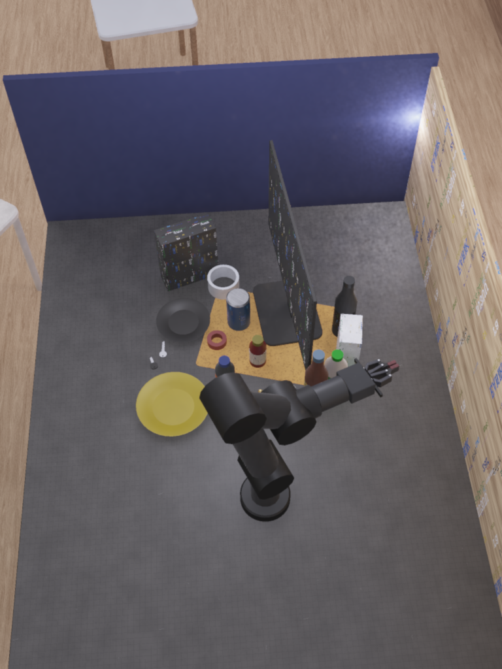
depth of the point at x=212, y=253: 2.42 m
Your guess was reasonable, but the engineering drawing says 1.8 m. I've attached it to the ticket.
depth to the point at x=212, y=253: 1.8 m
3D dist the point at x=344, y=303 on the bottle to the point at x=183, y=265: 0.36 m
